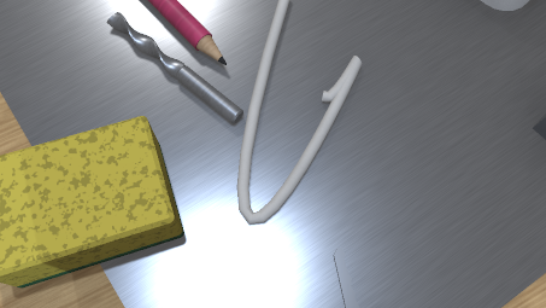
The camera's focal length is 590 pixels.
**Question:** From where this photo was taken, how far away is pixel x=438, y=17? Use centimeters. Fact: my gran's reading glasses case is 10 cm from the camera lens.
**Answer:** 35.9 cm.

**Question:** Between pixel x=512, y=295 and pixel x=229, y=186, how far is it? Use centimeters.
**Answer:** 16.1 cm.

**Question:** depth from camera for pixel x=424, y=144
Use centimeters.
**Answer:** 33.3 cm.

